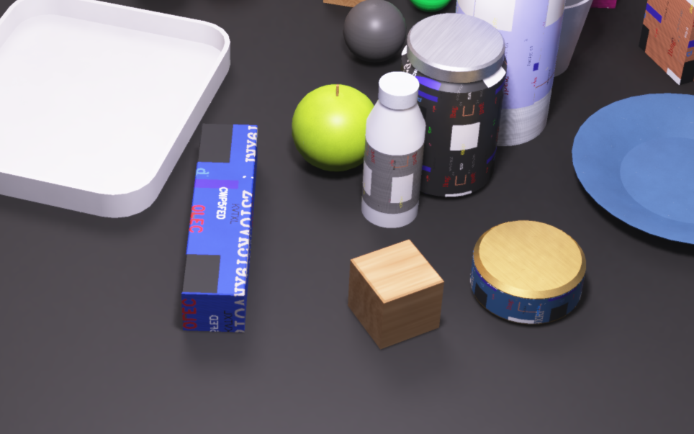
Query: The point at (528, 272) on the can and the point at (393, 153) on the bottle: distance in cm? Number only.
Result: 13.7
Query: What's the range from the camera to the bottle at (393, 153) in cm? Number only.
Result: 119.6
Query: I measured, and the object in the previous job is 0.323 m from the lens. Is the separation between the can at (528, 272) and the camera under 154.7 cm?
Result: Yes
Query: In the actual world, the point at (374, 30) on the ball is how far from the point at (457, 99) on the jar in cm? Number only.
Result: 19.4
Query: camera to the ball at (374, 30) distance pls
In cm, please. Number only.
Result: 137.1
